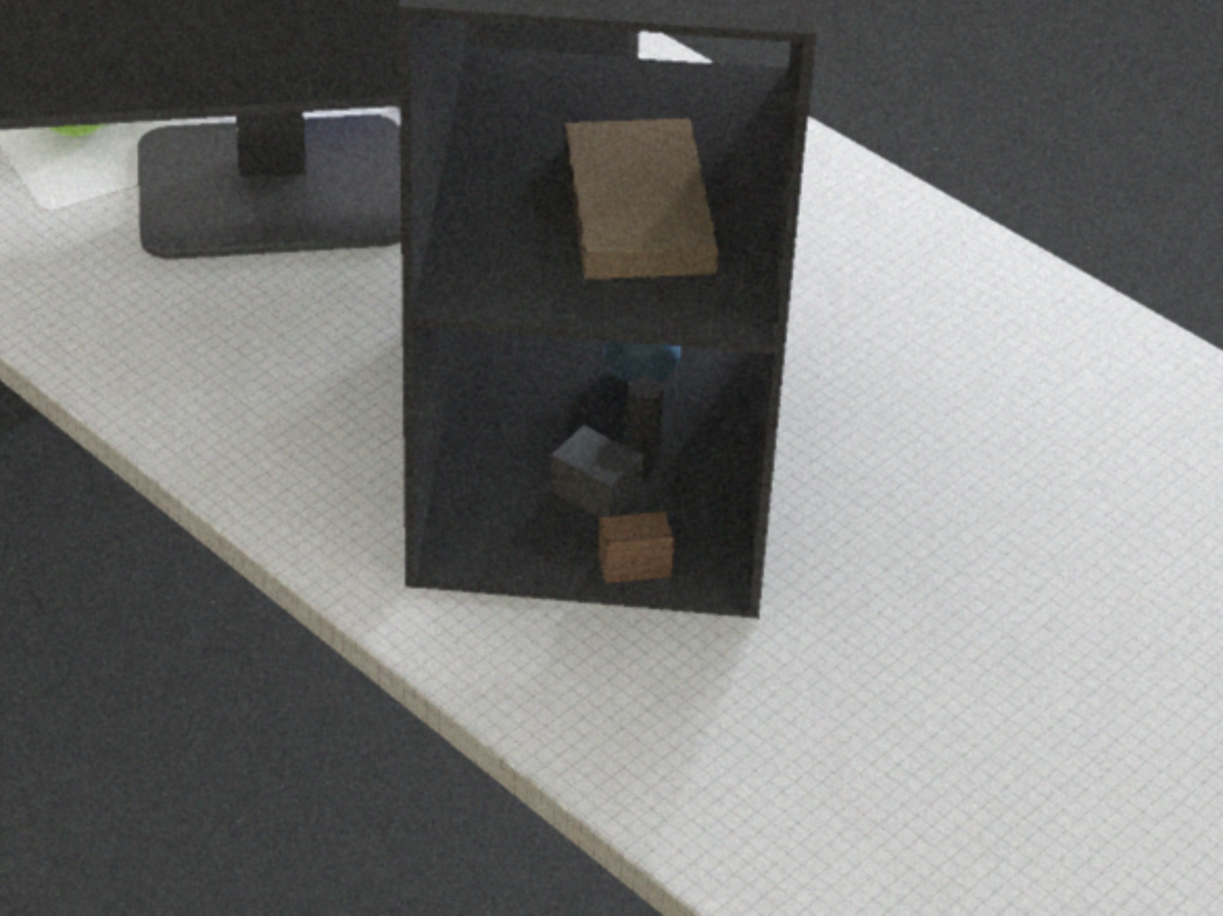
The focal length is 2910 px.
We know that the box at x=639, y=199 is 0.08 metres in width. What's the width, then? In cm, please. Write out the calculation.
Real size = 8.0 cm, as given
So the width is 8.0 cm.
